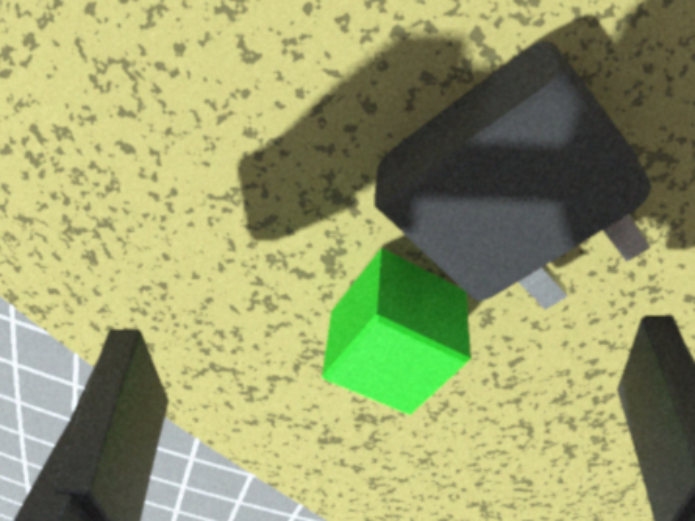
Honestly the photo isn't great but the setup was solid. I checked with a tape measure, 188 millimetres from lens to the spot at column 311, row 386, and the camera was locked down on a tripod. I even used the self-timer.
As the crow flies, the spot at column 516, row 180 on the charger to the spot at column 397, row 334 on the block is 42 millimetres.
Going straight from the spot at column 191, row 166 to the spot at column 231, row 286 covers 36 millimetres.
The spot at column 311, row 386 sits 188 millimetres from the camera.
